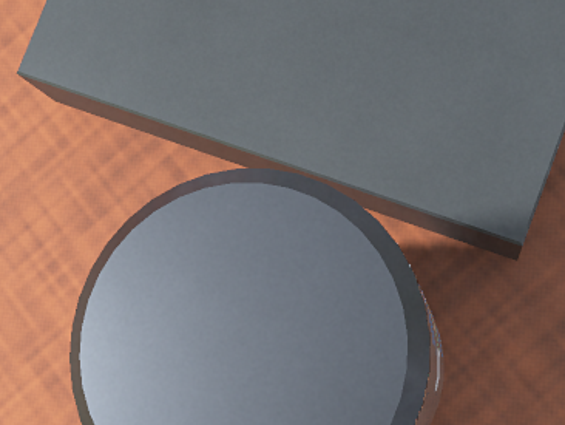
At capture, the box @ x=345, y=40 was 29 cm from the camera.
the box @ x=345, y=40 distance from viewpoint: 29 cm.
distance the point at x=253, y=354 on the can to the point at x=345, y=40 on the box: 13 cm.
